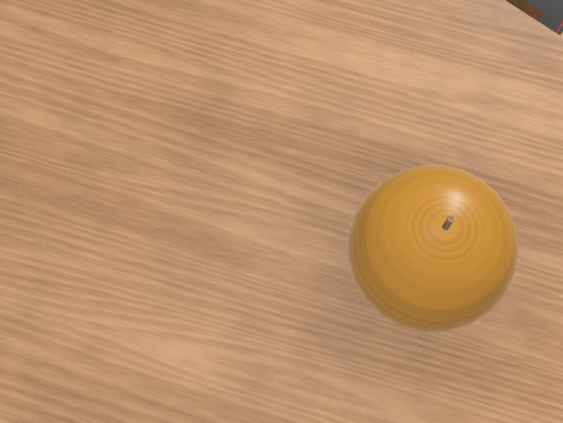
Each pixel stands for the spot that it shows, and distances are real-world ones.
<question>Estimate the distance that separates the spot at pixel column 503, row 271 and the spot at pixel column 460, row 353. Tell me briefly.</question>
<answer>5.5 cm or so.</answer>
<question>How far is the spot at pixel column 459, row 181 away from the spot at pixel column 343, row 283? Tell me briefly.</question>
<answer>That's roughly 7.4 cm.</answer>
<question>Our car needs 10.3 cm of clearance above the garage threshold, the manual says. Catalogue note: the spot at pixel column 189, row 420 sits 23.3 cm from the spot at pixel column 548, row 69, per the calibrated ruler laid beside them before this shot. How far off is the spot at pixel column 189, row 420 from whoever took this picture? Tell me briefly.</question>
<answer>36.8 cm from the camera.</answer>
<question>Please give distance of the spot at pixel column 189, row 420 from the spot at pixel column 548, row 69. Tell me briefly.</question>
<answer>Straight line: 23.3 cm.</answer>
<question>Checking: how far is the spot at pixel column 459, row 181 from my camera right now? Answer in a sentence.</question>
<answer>The camera is 34 cm from the spot at pixel column 459, row 181.</answer>
